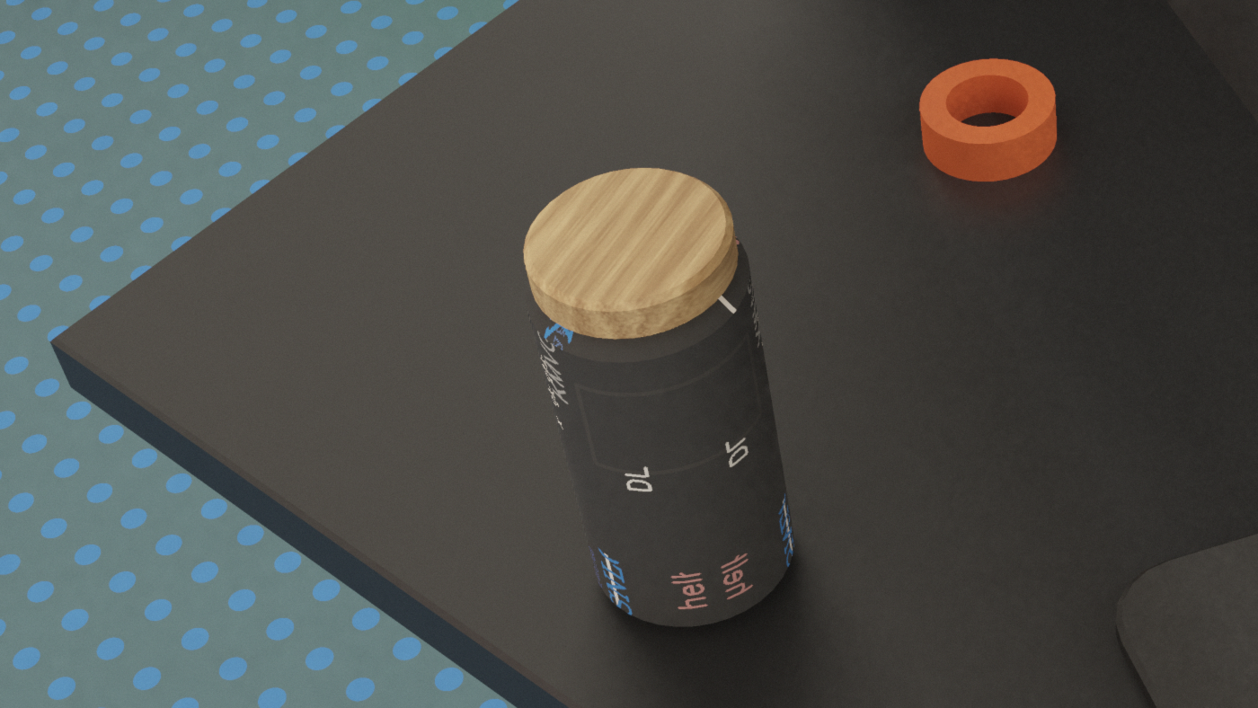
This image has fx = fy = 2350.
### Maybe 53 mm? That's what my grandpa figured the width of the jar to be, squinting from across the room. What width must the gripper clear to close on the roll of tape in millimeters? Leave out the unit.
51

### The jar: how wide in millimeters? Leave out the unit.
66

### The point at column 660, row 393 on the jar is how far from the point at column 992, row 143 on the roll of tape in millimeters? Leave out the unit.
258

